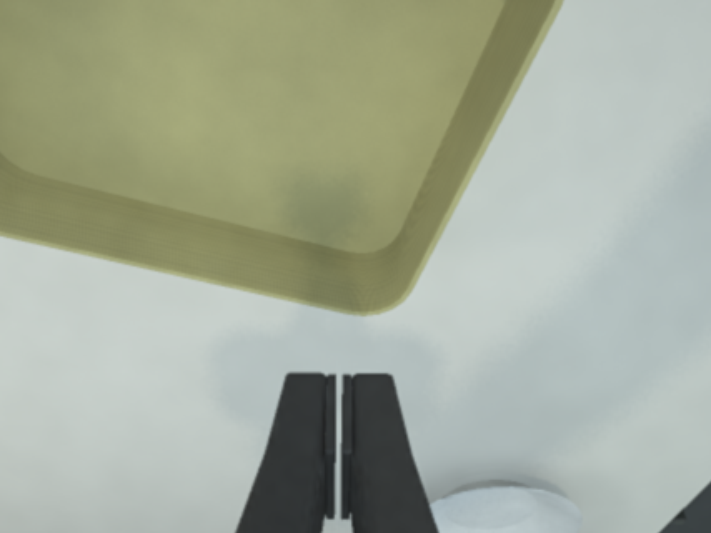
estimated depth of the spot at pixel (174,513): 0.478 meters
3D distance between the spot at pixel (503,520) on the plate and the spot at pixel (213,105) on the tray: 0.438 meters
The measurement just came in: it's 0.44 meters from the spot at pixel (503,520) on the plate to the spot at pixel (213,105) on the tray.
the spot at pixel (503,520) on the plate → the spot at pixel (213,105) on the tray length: 0.44 meters
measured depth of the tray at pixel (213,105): 0.224 meters
